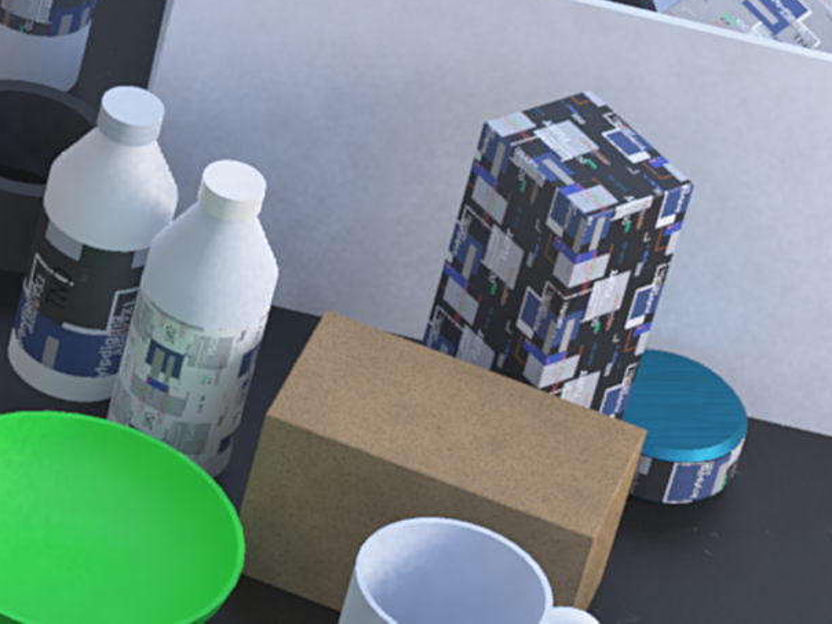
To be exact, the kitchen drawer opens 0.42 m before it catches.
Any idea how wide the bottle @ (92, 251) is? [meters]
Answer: 0.05 m
